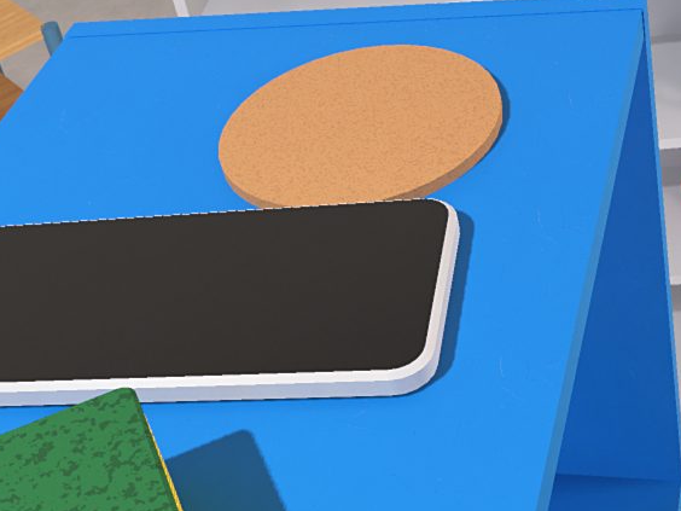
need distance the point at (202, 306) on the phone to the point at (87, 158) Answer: 10.8 centimeters.
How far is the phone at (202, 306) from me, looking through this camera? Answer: 36.9 centimeters.
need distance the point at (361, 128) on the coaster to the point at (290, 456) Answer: 13.1 centimeters.
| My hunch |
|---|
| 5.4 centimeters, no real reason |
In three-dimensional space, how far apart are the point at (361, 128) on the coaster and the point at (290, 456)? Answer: 13.1 centimeters.
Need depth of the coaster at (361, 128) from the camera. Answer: 42.8 centimeters.
